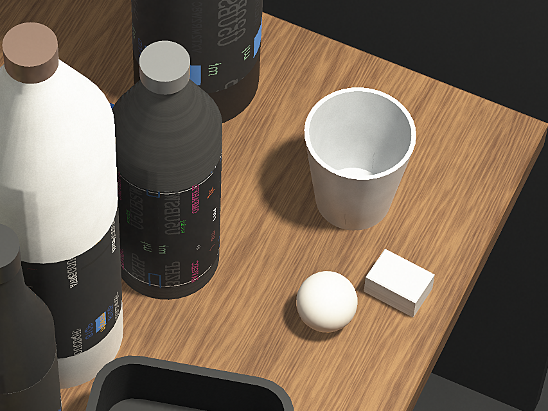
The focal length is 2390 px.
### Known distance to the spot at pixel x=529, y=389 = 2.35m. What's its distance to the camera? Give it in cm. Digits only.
235

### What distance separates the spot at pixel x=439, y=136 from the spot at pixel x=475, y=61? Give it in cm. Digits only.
33

